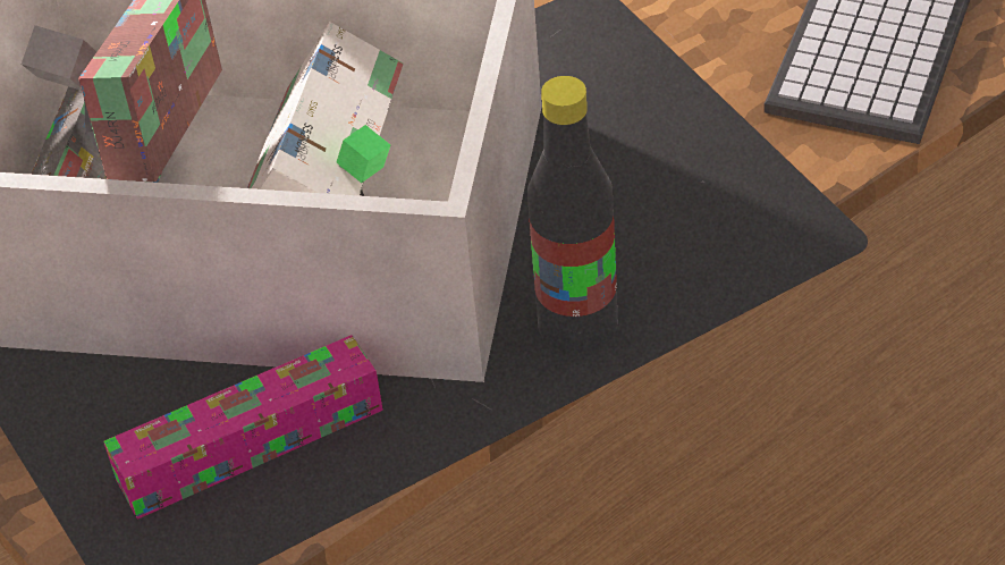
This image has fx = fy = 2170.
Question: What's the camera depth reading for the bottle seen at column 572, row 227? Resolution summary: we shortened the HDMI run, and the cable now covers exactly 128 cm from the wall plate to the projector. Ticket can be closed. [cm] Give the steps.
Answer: Actual span ~ 5.9 cm
Endpoints: (529, 217), (612, 211)
Span in pixels = sqrt((612 - 529)**2 + (217 - 211)**2) = 83 px
Distance from the camera = focal length * actual span / span in pixels = 2170 * 5.9 / 83 = 154.3 cm
